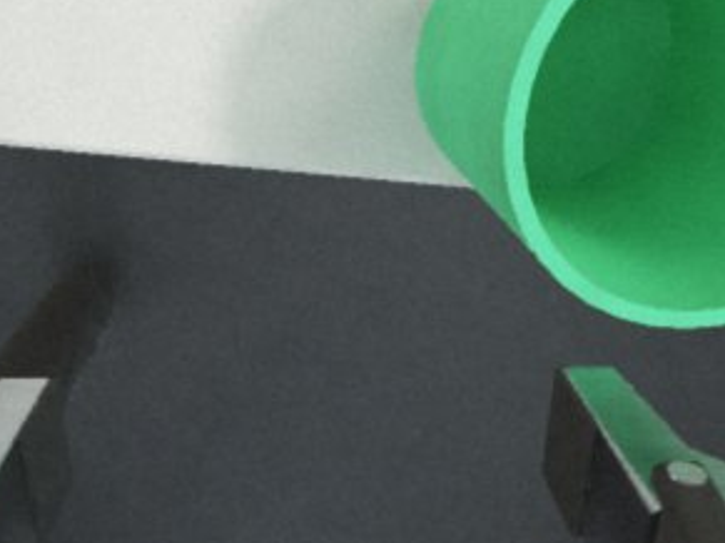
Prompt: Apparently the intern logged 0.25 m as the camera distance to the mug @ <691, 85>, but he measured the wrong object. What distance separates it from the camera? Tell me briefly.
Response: Looks like 0.216 m.

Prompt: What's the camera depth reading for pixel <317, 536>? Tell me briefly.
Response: 1.191 m, roughly.

